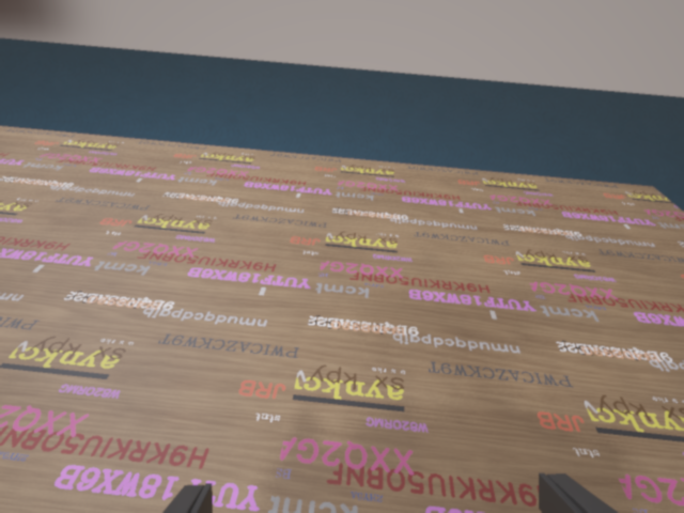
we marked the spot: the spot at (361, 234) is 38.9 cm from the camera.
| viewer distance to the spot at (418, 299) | 31.8 cm. |
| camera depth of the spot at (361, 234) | 38.9 cm. |
